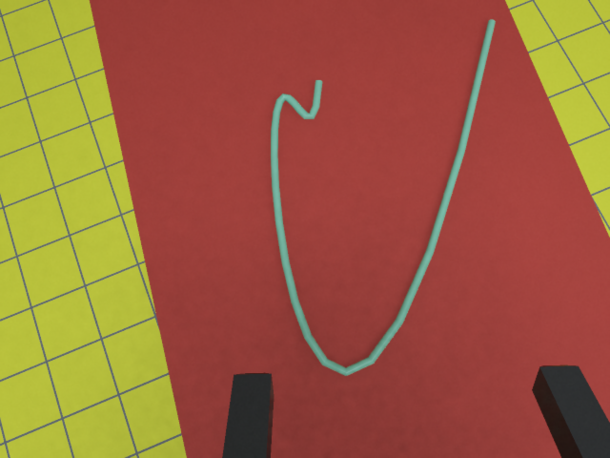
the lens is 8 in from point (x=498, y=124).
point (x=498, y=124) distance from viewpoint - 8 in
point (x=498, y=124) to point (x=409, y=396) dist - 4 in
